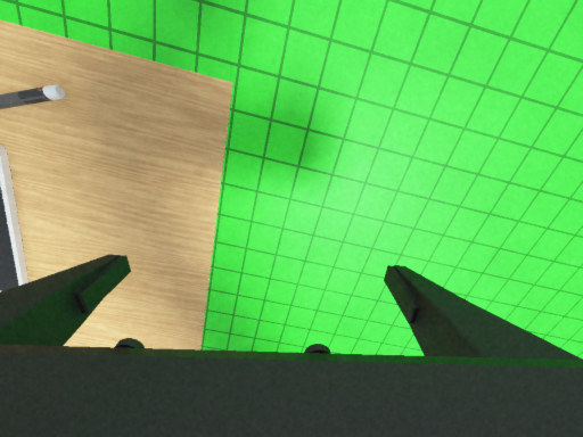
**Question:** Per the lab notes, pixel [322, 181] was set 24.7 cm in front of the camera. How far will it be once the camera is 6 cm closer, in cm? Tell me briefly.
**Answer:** That comes to 18.7 cm.

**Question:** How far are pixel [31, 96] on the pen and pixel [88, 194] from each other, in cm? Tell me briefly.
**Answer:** Straight line: 9.7 cm.

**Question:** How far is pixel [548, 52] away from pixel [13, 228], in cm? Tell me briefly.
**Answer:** Straight line: 56.9 cm.

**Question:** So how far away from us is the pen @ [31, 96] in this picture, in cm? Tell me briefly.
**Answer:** It's 20.7 cm away.

